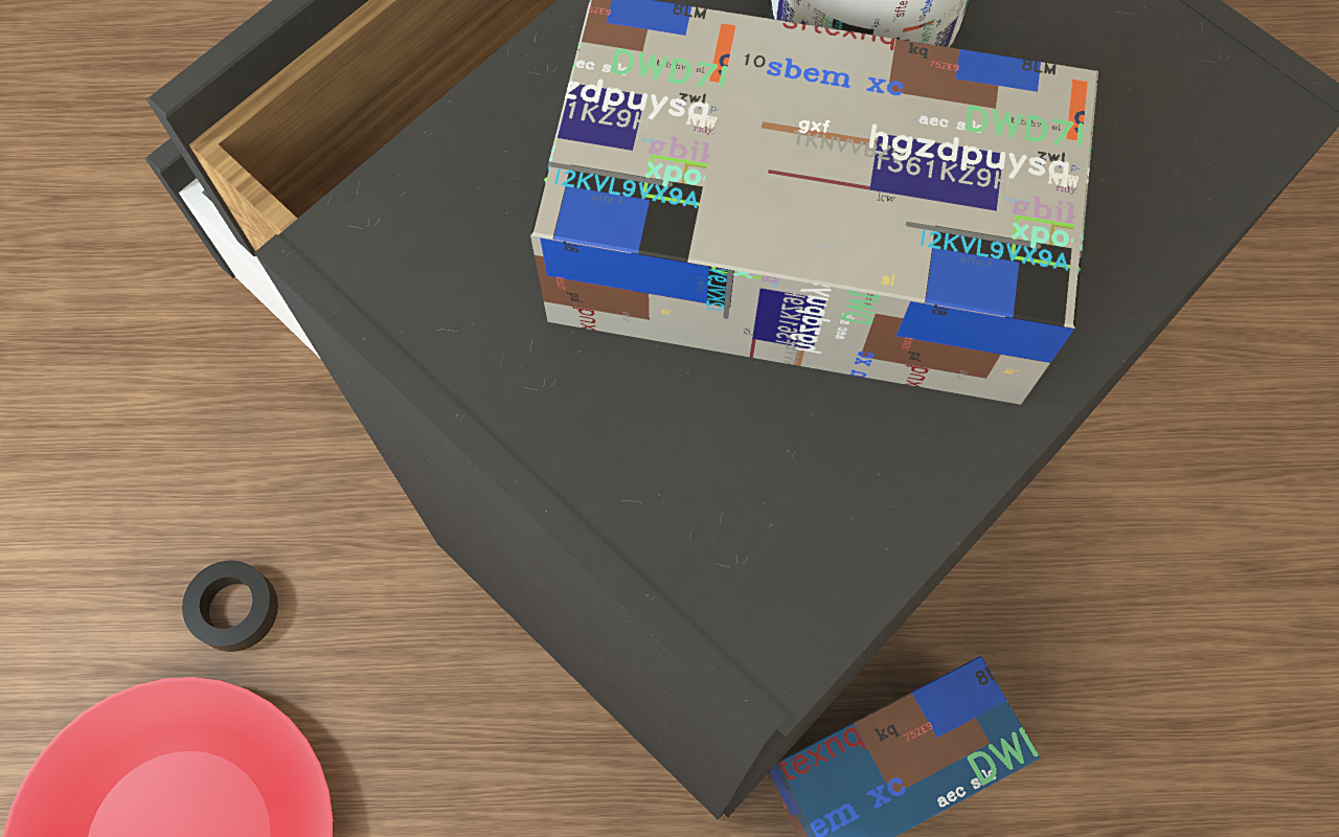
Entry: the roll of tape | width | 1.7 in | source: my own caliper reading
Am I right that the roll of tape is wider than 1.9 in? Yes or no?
No.
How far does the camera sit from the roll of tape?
24.2 in.
